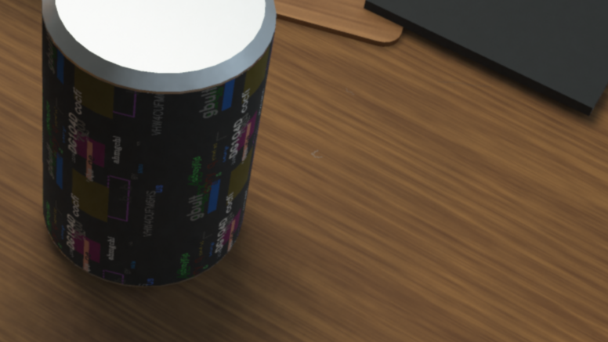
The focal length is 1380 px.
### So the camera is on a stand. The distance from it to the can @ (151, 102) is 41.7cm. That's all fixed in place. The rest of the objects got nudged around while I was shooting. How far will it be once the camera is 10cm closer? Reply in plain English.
That would be 31.7cm.

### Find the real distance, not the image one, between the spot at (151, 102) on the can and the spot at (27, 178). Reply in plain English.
The segment joining the spot at (151, 102) on the can and the spot at (27, 178) has a length of 12cm.

